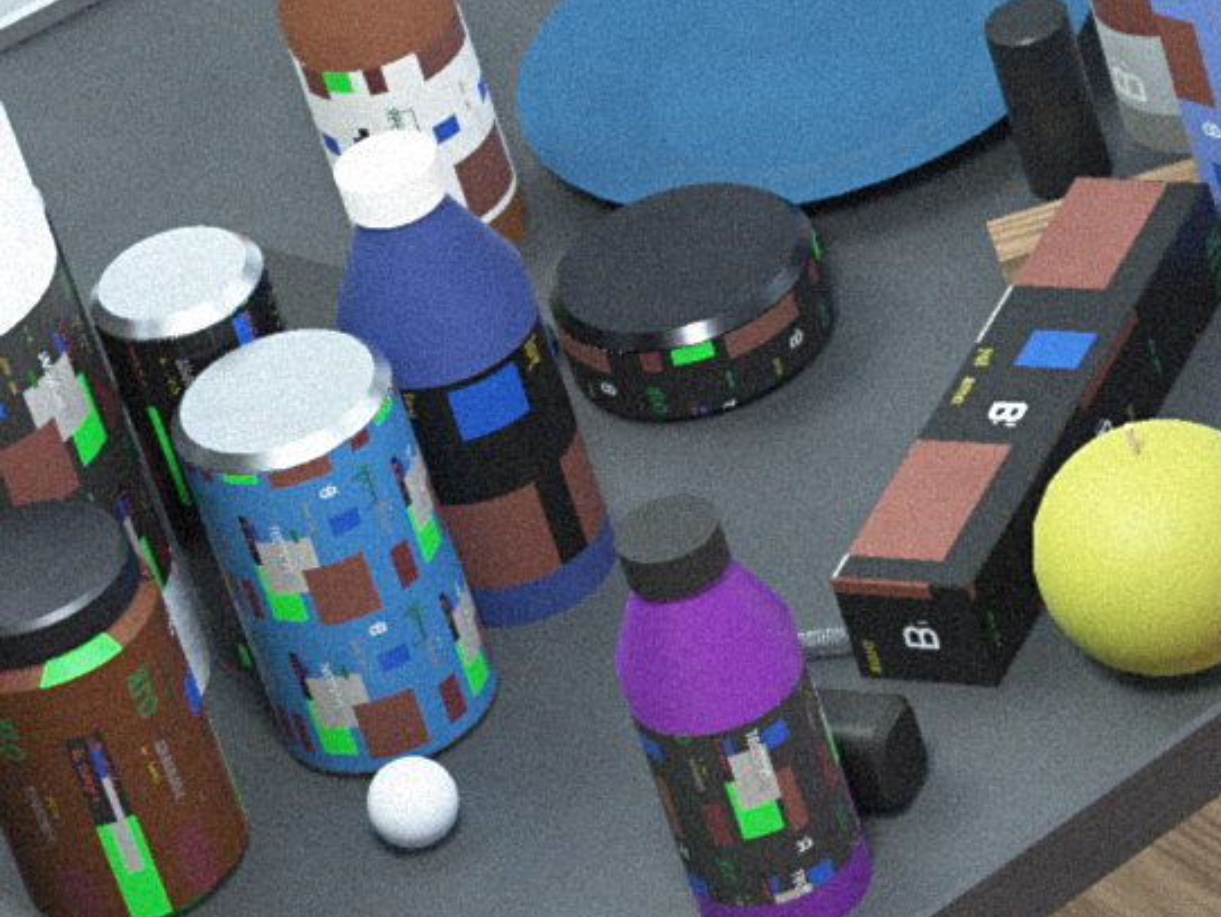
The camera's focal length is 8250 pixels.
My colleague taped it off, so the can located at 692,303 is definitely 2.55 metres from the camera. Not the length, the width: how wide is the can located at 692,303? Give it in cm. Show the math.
Depth ≈ 255.0 cm (as stated)
Opposite edges: (564, 344), (821, 259)
Apparent span = √((821 - 564)² + (344 - 259)²) = 271 px
Actual span = depth · apparent span / focal length = 255.0 · 271 / 8250 = 8.4 cm
